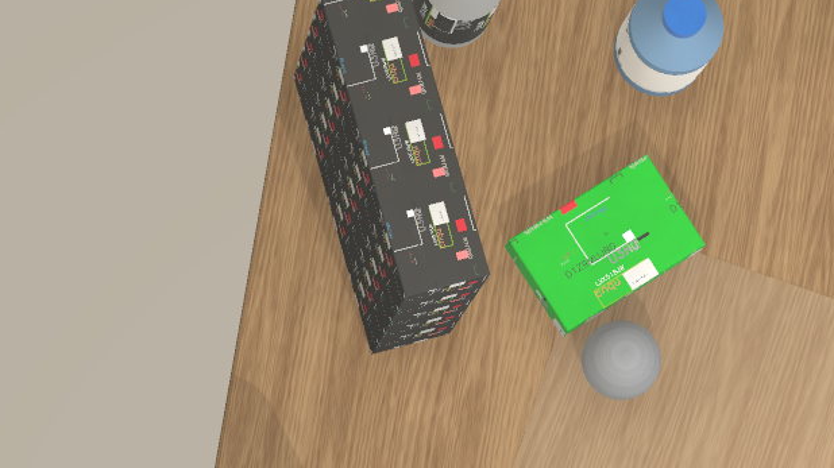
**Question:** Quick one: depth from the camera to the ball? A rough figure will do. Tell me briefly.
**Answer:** Approximately 12 feet.

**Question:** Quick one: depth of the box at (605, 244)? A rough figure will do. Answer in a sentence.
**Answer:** The box at (605, 244) sits about 12 feet away.

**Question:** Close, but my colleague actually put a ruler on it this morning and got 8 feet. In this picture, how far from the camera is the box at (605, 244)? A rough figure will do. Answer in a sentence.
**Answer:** It's 8 feet.

